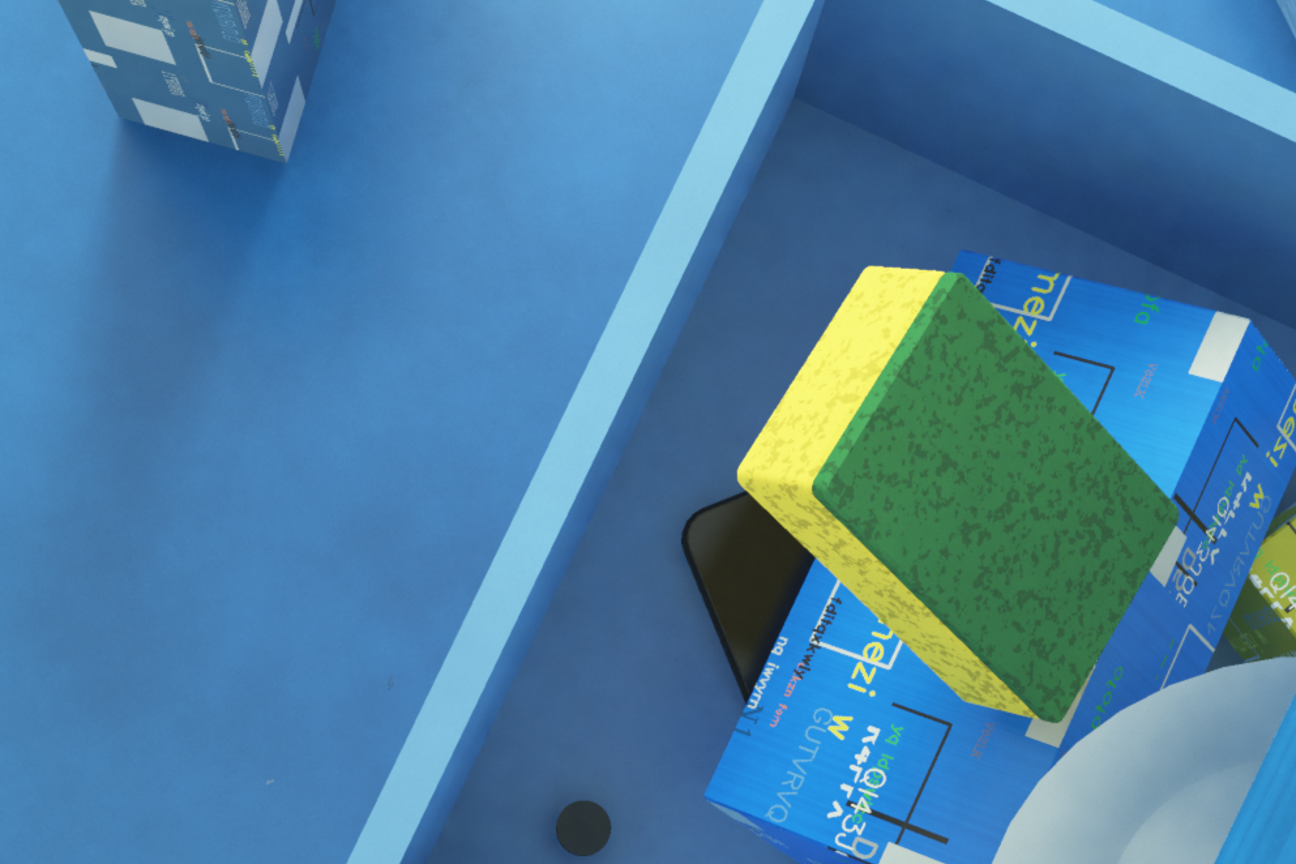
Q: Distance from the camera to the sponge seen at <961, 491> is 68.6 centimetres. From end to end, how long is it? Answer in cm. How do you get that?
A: Depth ≈ 68.6 cm (given)
Endpoints: (817, 346), (1112, 631)
Apparent span = √((1112 - 817)² + (631 - 346)²) = 410 px
Focal length ≈ 3080 px
True span = depth × apparent span / focal length = 68.6 × 410 / 3080 = 9.1 cm
